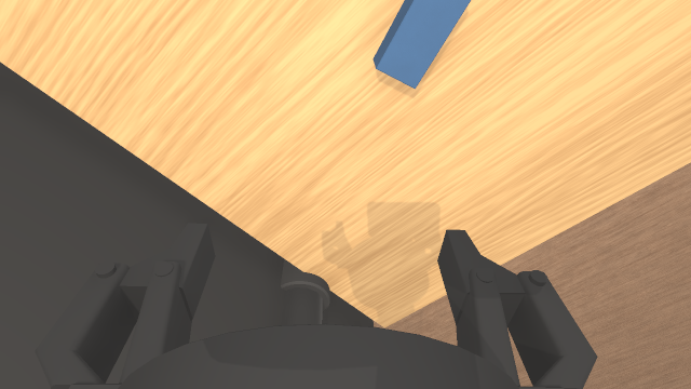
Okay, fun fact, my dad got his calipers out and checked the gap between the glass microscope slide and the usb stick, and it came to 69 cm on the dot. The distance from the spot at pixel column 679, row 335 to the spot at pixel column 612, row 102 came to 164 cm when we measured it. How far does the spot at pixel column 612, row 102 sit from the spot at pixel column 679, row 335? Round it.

Straight line: 164 cm.

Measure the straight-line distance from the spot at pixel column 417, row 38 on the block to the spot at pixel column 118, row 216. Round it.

28 cm

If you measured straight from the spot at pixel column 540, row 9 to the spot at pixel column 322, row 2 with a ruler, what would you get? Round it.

Straight line: 16 cm.

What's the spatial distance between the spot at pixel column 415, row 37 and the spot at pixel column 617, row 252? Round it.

I get 122 cm.

